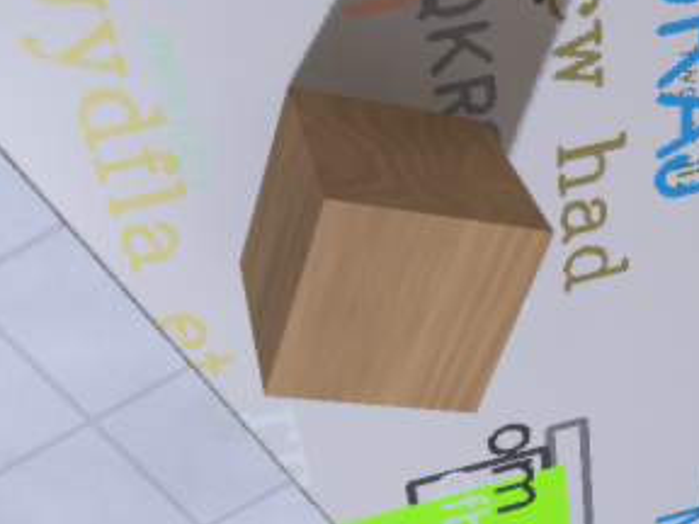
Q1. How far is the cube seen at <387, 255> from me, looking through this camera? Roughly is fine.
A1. 0.16 m

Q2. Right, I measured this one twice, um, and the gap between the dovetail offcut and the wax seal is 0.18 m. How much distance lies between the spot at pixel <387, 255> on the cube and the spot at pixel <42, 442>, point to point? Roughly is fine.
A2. 0.09 m

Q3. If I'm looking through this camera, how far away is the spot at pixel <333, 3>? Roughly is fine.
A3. 0.18 m

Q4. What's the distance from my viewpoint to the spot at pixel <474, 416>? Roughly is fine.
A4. 0.24 m

